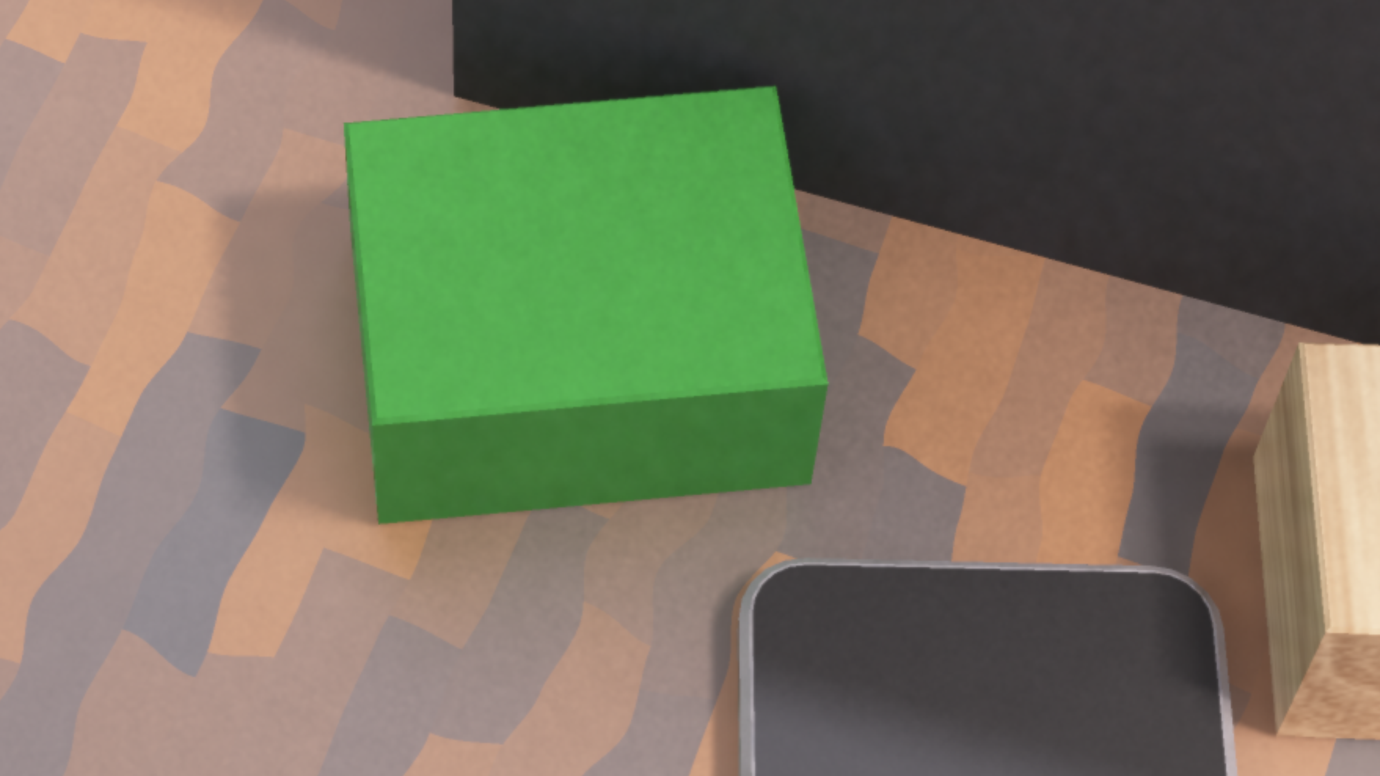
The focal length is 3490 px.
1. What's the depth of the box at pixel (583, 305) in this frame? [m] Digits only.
0.543
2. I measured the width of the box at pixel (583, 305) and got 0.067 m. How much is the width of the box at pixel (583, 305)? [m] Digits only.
0.067
